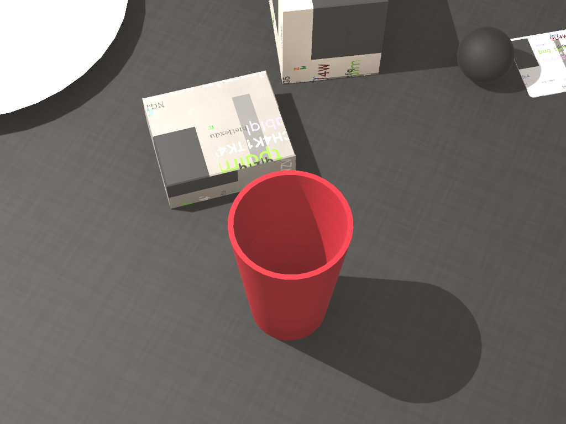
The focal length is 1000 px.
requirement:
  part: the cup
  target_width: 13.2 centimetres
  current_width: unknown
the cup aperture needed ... 6.3 centimetres
